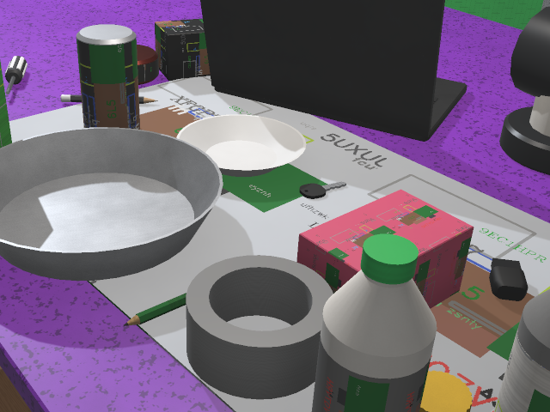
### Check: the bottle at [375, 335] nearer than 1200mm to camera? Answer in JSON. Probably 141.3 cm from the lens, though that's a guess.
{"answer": true}

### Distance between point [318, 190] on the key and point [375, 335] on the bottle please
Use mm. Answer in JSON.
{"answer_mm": 386}

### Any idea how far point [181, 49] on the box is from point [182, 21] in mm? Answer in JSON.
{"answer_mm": 62}

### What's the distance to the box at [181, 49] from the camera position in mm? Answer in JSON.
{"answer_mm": 1016}

